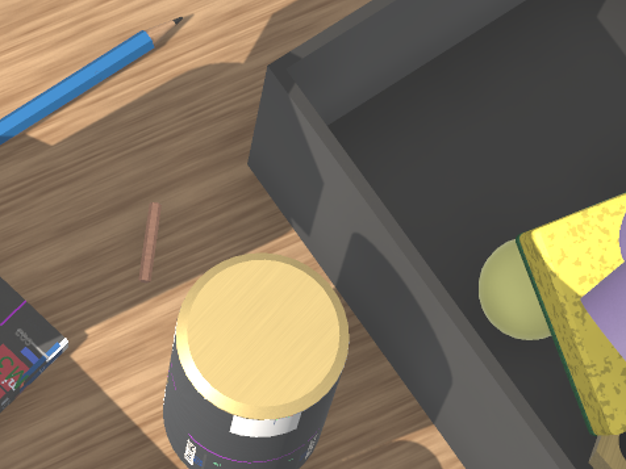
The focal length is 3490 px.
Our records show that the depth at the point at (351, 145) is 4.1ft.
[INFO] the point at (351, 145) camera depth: 4.1ft.
